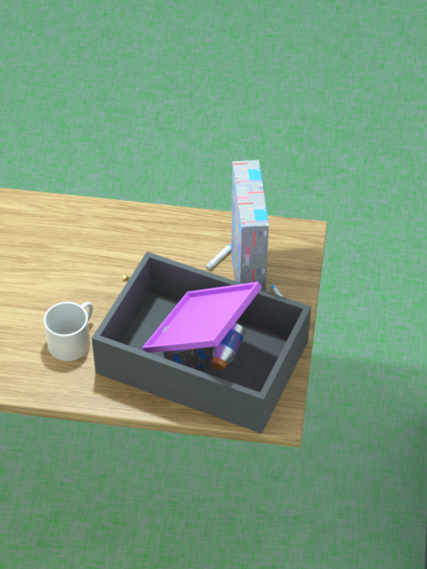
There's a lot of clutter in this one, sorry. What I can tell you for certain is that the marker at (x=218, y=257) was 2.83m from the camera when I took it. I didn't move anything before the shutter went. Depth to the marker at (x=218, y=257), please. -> Based on your figure, 2.83m.
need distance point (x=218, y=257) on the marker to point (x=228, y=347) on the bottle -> Straight line: 0.32m.
